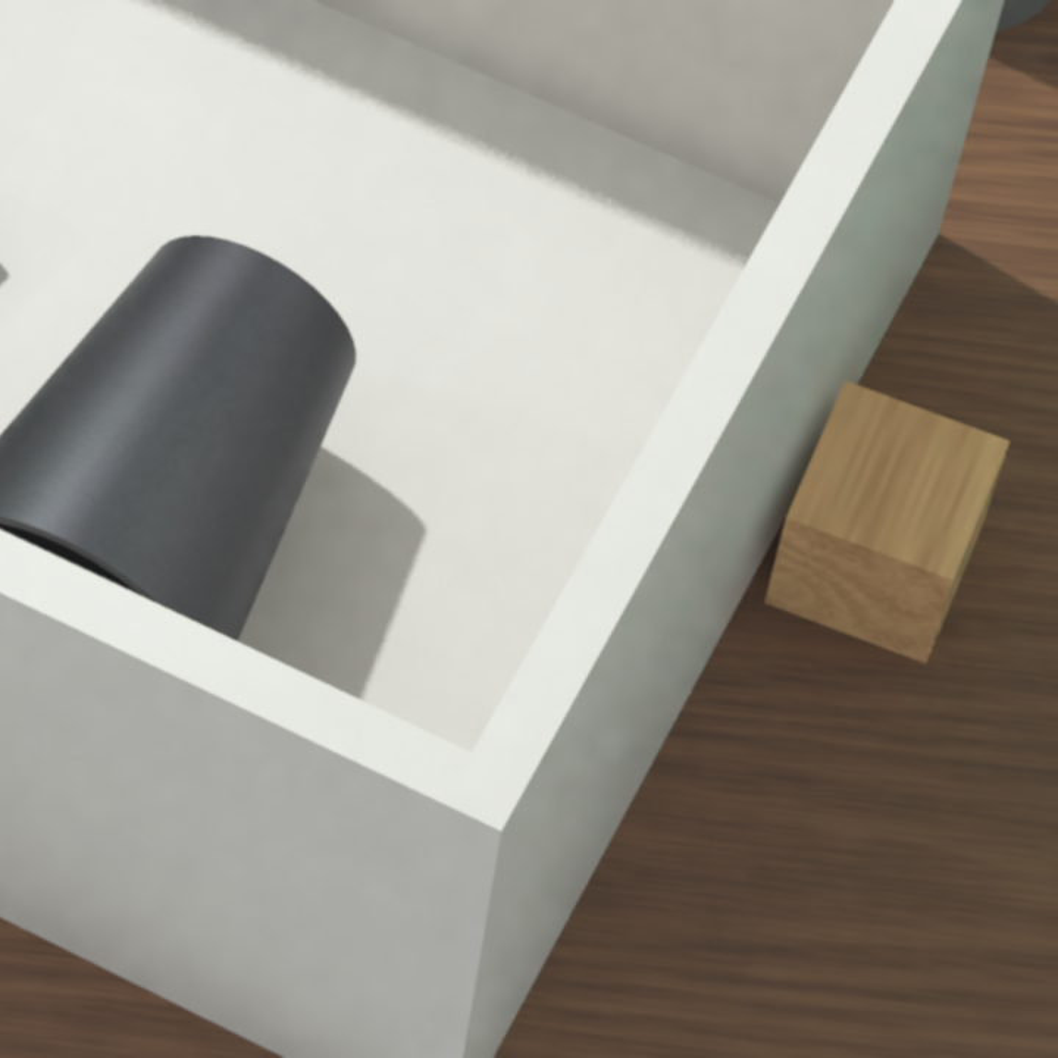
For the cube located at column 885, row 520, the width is 45 millimeters.
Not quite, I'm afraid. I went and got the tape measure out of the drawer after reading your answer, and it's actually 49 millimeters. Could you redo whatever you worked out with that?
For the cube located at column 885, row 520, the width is 49 millimeters.
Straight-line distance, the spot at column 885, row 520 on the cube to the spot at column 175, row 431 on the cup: 198 millimeters.
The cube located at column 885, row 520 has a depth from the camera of 1291 millimeters.
